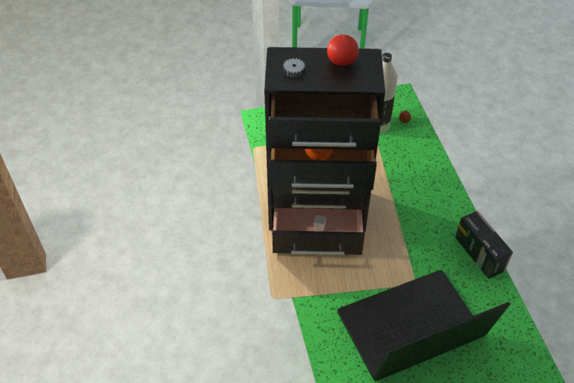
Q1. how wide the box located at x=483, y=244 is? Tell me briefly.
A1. roughly 0.11m

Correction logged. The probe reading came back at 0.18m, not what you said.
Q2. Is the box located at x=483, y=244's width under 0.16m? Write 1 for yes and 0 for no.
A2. 0

